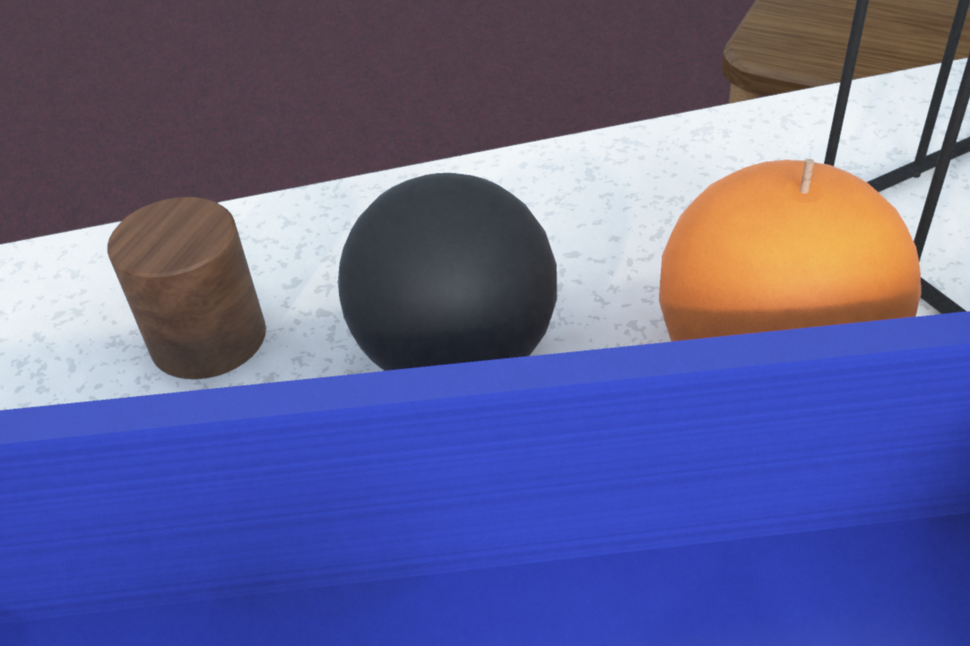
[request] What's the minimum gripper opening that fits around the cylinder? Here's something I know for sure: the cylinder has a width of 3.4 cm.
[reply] 3.4 cm
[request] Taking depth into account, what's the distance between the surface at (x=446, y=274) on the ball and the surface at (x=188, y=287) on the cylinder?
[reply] 7.7 cm
